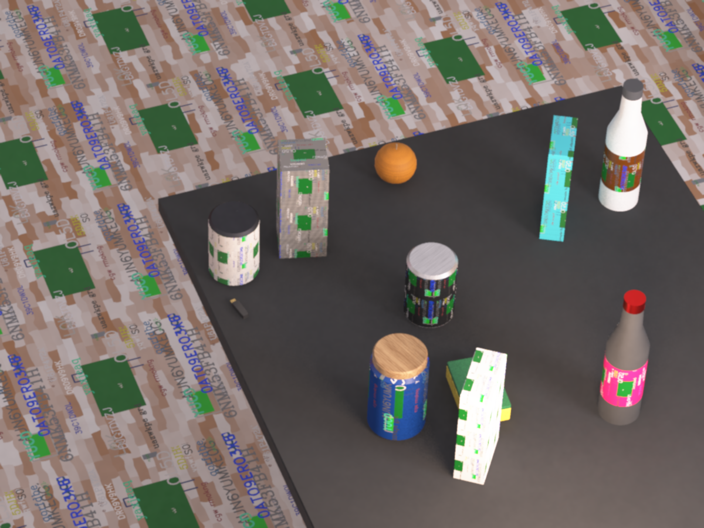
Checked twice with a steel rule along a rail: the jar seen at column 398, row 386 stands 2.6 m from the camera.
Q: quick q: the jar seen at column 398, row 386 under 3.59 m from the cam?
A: Yep
